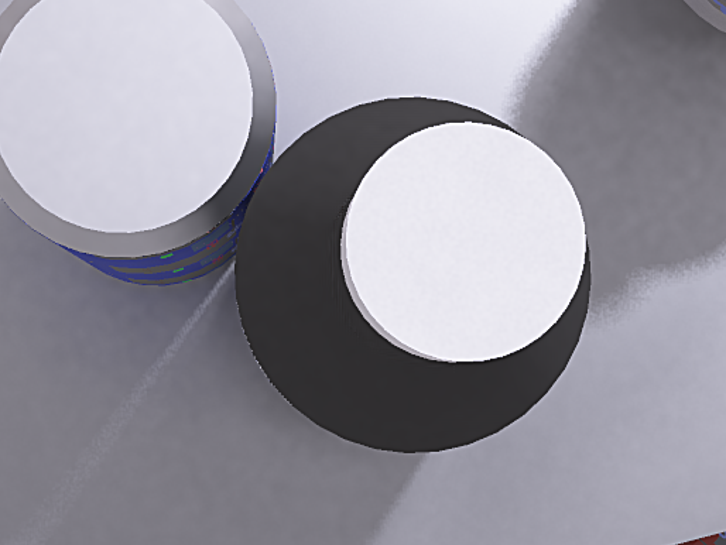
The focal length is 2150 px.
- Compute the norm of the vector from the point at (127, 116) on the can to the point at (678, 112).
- 18.1 centimeters.
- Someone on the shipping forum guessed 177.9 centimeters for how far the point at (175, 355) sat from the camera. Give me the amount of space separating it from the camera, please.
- 49.8 centimeters.
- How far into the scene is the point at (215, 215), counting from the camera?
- 36.8 centimeters.
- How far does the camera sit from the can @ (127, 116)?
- 36.5 centimeters.
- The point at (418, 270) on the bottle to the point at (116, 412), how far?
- 23.8 centimeters.
